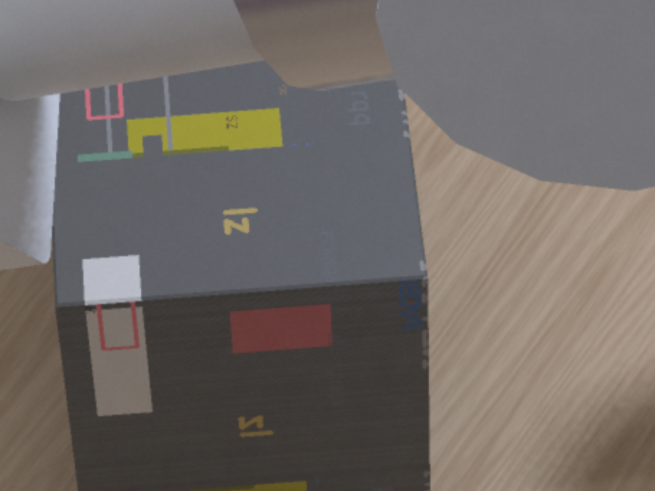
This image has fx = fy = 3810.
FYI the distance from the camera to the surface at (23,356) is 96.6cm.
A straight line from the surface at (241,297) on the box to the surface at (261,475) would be 6.6cm long.
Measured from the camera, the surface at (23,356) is 96.6cm away.
